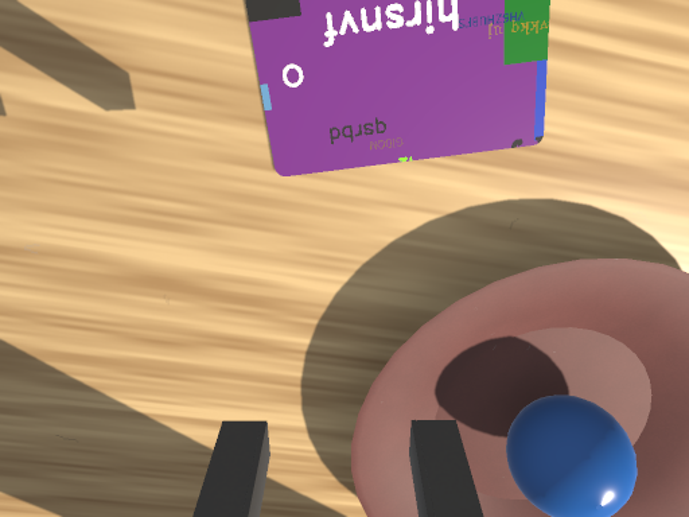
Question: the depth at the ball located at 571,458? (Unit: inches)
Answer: 6.2 inches

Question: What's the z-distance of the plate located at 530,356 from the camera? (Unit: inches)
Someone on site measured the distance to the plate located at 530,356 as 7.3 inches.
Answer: 7.3 inches

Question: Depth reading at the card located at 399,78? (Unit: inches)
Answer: 5.8 inches

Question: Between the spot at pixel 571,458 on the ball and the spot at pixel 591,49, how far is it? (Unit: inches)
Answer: 5.1 inches

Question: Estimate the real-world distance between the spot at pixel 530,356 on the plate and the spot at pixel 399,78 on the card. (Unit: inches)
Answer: 4.5 inches

